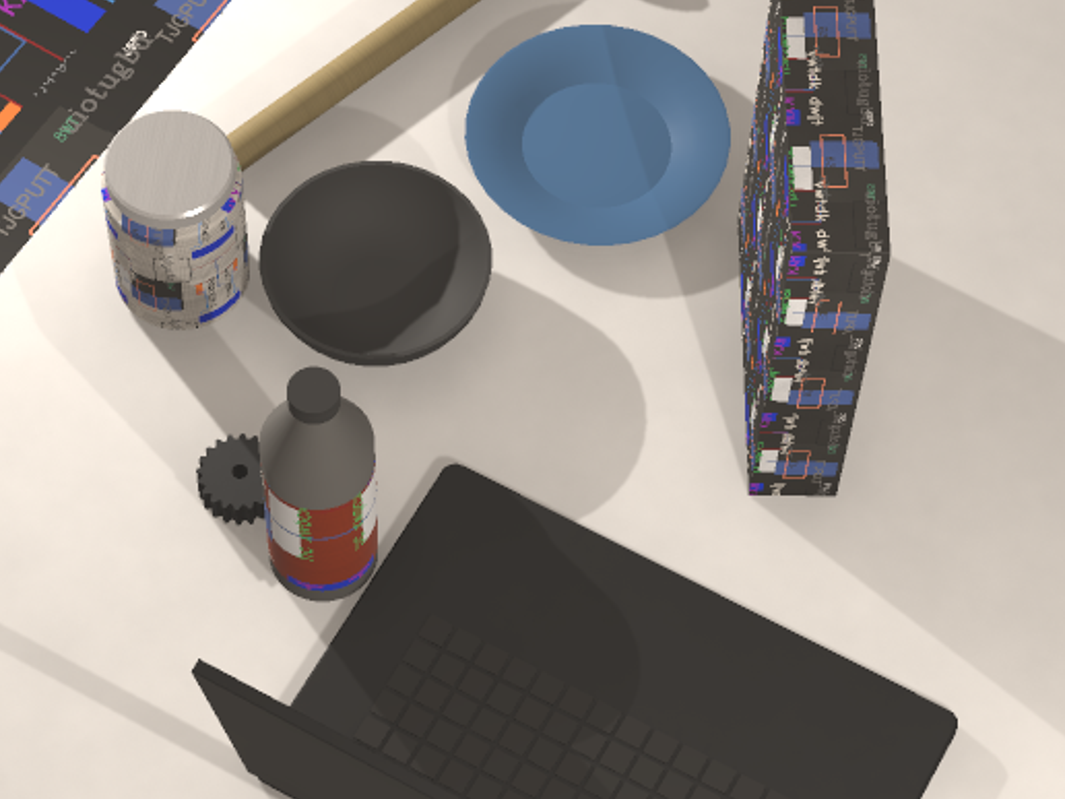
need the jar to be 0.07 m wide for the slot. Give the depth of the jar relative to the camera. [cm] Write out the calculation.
Physical span: about 8.3 cm
Opposite edges: (109, 229), (244, 210)
Span in the image = sqrt((244 - 109)^2 + (229 - 210)^2) = 136 px
Focal length: about 3350 px
Depth = focal length * physical span / span in the image = 3350 * 8.3 / 136 = 204.4 cm
